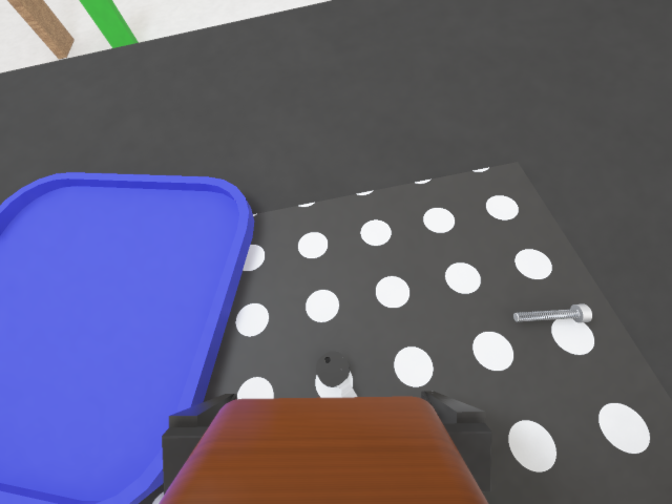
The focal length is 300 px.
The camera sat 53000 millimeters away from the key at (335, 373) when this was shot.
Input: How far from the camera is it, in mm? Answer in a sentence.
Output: 53000 millimeters can't be right. It looks like about 191 millimeters.
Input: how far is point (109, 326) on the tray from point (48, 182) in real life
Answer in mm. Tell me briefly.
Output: approx 176 millimeters
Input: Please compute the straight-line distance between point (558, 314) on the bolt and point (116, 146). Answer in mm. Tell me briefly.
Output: 431 millimeters or so.
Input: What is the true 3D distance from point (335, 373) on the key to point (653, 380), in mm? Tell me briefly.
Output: ~185 millimeters
